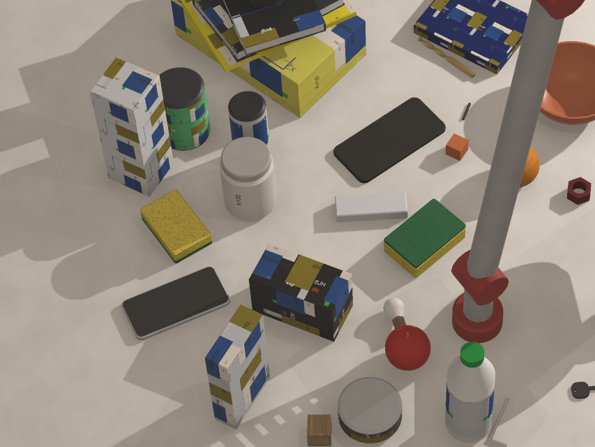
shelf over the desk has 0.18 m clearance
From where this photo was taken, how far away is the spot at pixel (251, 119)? 2.8 m.
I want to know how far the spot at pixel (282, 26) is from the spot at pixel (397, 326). 0.48 m.
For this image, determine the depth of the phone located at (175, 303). 2.79 m.
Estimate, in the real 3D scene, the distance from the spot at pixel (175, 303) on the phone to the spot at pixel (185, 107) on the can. 0.28 m.
